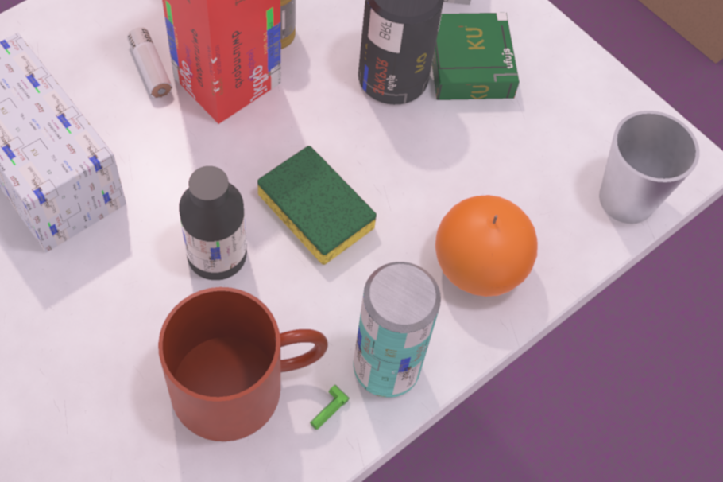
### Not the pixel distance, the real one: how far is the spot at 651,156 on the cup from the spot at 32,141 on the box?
I get 51.5 cm.

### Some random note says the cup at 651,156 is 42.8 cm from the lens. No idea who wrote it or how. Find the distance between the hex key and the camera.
Its depth is about 79.5 cm.

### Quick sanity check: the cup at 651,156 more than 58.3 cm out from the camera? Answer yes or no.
yes

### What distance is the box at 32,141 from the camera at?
That's 83.2 cm.

